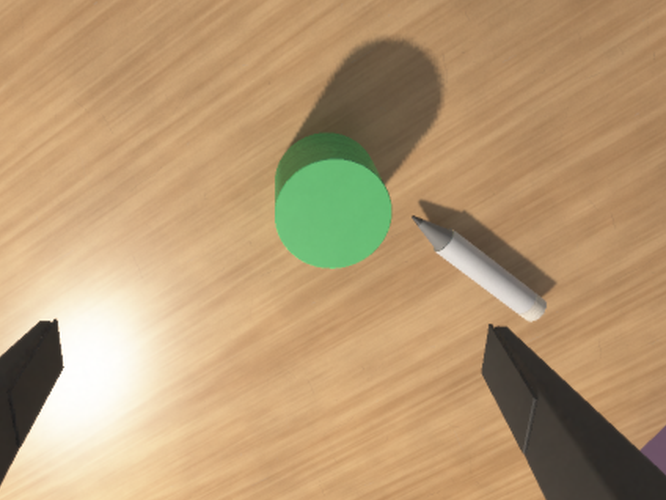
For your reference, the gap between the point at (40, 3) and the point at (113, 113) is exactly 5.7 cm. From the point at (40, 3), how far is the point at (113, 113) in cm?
5.7 cm.
